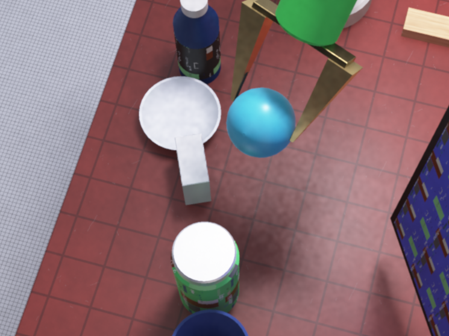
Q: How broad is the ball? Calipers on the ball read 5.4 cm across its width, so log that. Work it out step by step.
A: Physical size = 5.4 cm (given)
Answer: 5.4 cm
